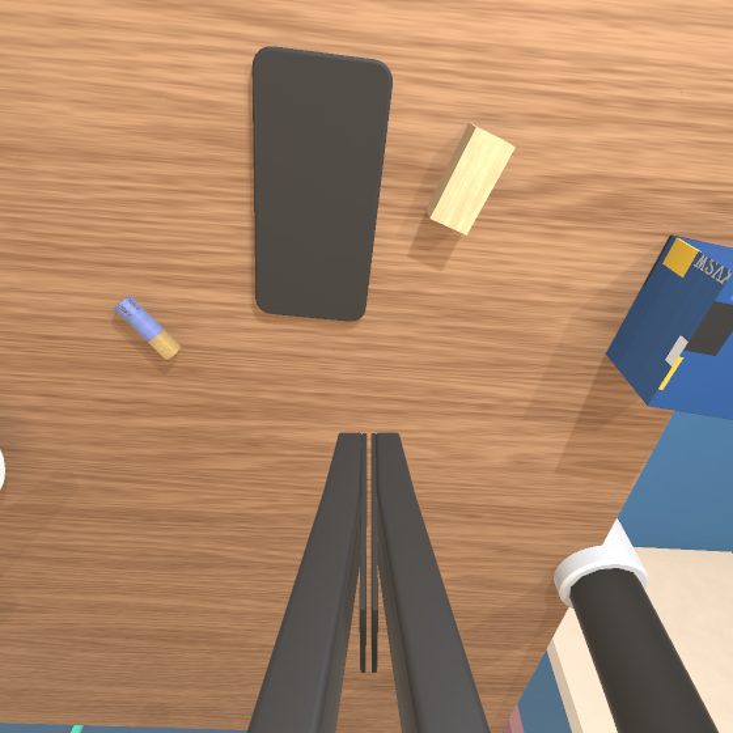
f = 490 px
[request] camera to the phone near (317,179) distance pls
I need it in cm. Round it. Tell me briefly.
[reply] Looks like 30 cm.
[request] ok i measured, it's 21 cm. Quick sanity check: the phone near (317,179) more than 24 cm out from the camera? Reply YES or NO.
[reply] NO.
